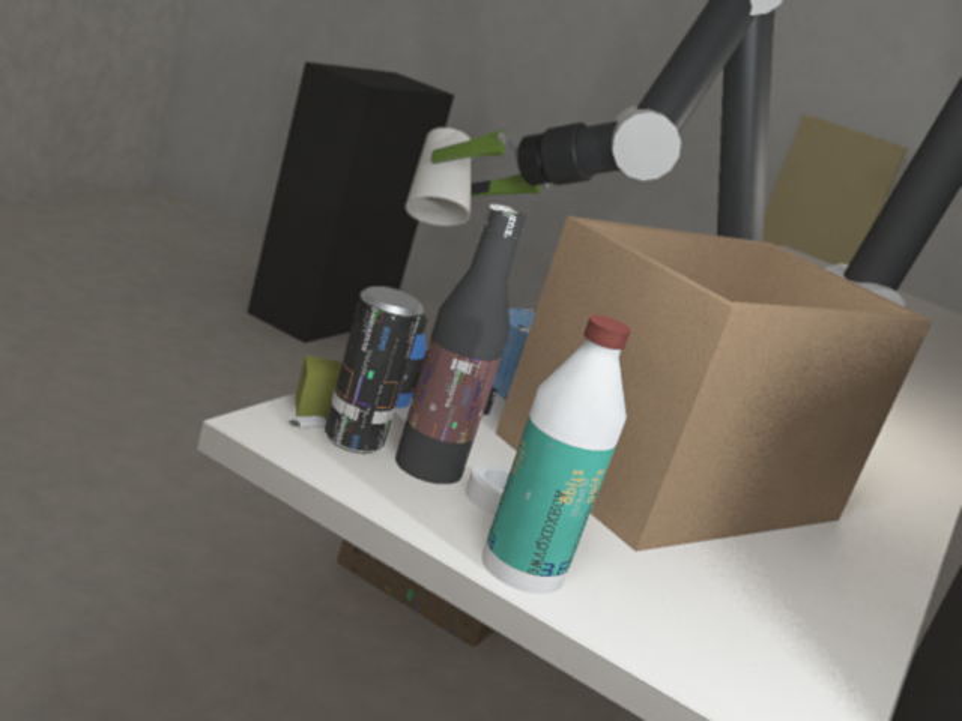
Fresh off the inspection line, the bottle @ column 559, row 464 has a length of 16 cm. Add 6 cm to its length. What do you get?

22 cm

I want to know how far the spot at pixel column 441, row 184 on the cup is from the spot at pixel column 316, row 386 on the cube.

About 34.5 cm

